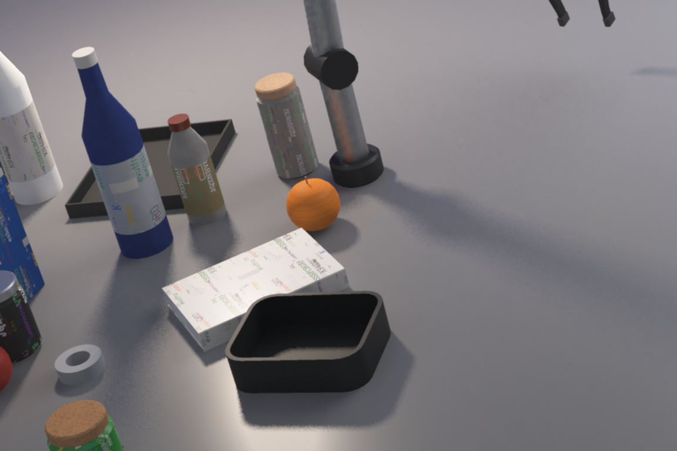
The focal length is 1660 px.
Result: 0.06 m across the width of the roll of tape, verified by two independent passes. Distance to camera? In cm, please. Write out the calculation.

True span ≈ 6.0 cm (given)
Edges: (57, 373), (102, 356)
Apparent span = √((102 - 57)² + (373 - 356)²) = 48 px
Depth = focal length · true span / apparent span = 1660 · 6.0 / 48 = 207.5 cm
